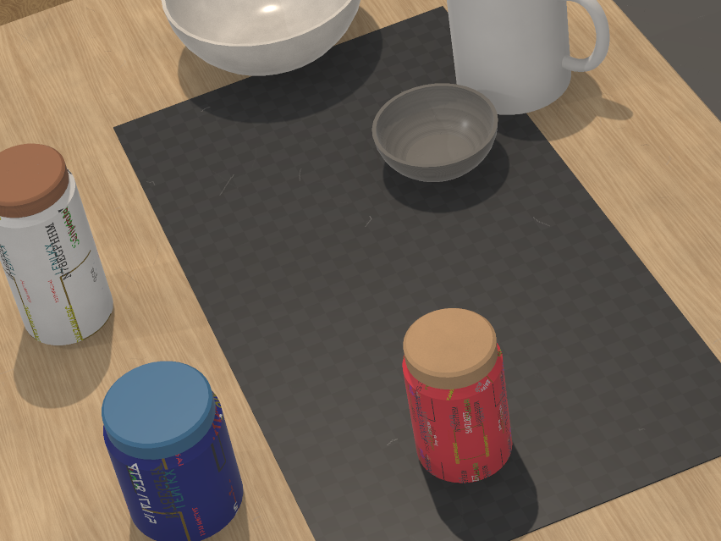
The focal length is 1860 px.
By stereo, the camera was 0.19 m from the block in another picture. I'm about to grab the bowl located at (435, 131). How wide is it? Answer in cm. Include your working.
Distance ~ 138.7 cm
Endpoints: (372, 132), (496, 132)
Span in the image = 496 - 372 = 124 px
Actual span = distance * span in the image / focal length = 138.7 * 124 / 1860 = 9.2 cm
